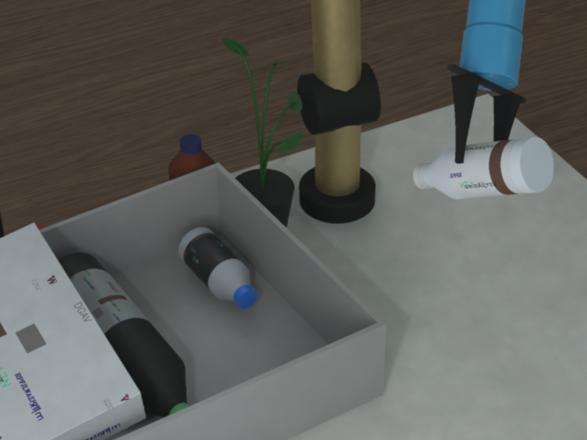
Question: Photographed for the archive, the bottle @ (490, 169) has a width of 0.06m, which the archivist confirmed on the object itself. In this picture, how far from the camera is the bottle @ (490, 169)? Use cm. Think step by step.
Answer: Physical size = 6.0 cm (given)
Edge pixels: (480, 143), (486, 196)
Apparent size = sqrt((486 - 480)**2 + (196 - 143)**2) = 53 px
Focal length ~ 1490 px
Distance from the camera = focal length * physical size / apparent size = 1490 * 6.0 / 53 = 168.7 cm
